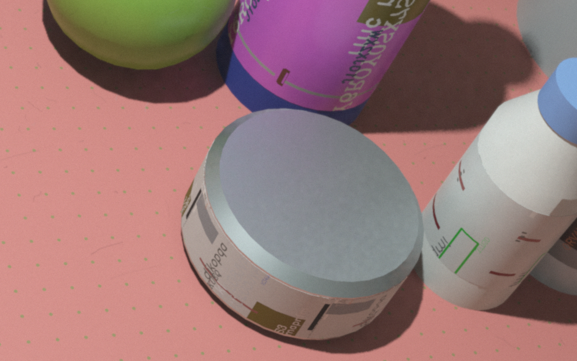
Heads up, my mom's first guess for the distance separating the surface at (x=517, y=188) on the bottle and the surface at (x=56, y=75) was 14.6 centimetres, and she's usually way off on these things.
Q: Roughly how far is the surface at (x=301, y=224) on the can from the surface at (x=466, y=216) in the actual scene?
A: 6.6 centimetres
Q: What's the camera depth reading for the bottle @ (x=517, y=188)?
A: 52.2 centimetres
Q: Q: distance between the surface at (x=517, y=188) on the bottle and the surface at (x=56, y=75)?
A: 18 centimetres
